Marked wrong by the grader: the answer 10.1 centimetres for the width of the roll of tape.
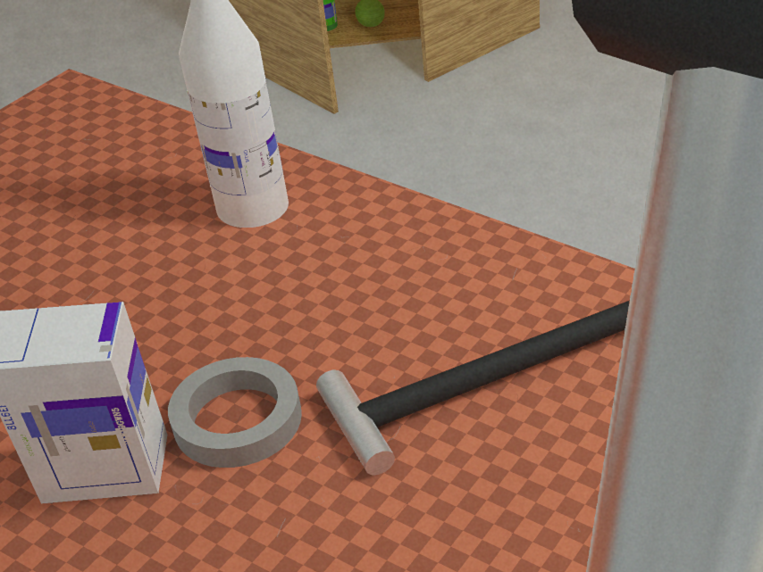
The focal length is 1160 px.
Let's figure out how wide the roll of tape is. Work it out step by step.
Distance ≈ 99.4 cm
Edge pixels: (172, 428), (298, 396)
Apparent span = √((298 - 172)² + (428 - 396)²) = 130 px
Physical span = distance · apparent span / focal length = 99.4 · 130 / 1160 = 11.1 cm
